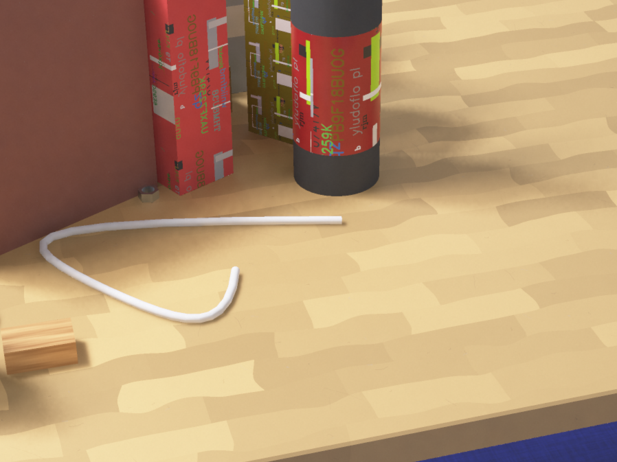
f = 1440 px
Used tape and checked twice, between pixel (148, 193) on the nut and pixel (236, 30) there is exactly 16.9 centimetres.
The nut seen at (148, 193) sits 92.1 centimetres from the camera.
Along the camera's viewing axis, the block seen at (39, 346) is 77 centimetres out.
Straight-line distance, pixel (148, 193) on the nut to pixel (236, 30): 16.9 centimetres.
